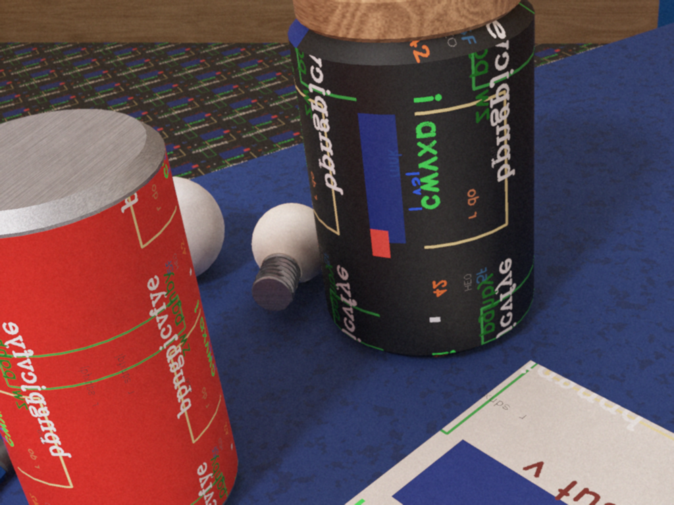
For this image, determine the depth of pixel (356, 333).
The distance between the lens and pixel (356, 333) is 34.5 cm.

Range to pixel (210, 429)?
Pixel (210, 429) is at a depth of 27.5 cm.

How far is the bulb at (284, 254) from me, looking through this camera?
The z-distance from the camera to the bulb at (284, 254) is 37 cm.

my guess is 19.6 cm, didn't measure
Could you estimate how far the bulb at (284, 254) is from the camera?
Seen from the camera, the bulb at (284, 254) lies at a depth of 37 cm.

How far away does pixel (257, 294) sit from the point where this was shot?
Pixel (257, 294) has a depth from the camera of 36.1 cm.

